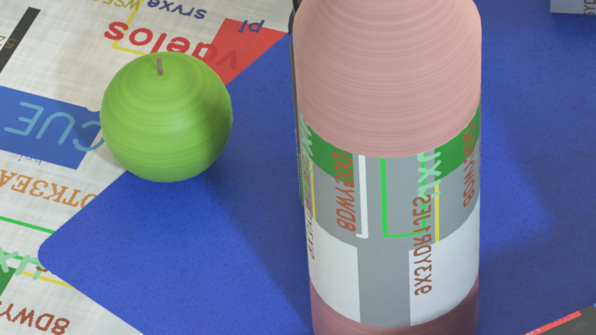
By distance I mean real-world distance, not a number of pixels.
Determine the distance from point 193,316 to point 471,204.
Somewhere around 16.1 cm.

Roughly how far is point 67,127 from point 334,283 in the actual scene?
About 21.2 cm apart.

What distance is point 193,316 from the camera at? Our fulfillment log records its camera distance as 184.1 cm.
184.1 cm from the camera.

